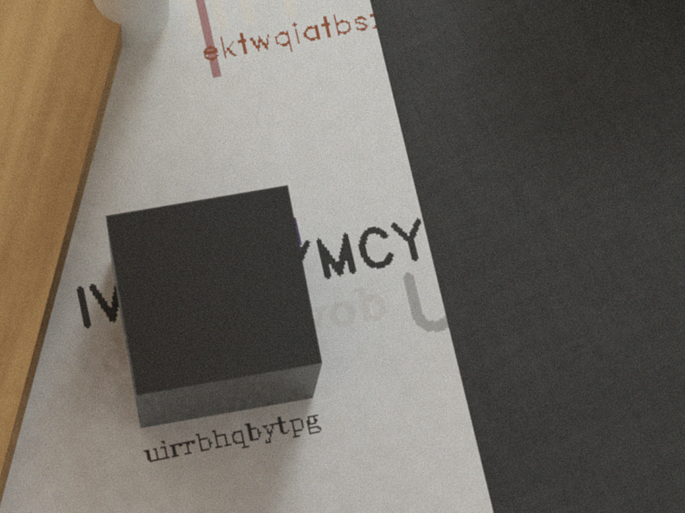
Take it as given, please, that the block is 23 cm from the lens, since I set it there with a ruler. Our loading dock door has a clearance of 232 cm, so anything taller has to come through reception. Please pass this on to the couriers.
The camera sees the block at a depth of 23 cm.
